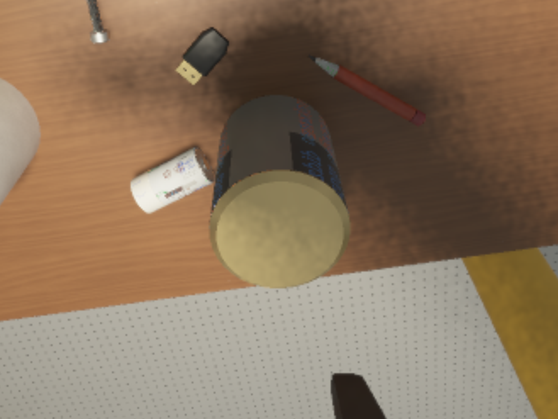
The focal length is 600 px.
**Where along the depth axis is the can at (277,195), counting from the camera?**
11.6in.

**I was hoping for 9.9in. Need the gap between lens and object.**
11.6in.

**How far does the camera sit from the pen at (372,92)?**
14.8in.

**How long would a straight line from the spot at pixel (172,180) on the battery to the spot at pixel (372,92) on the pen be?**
5.4in.

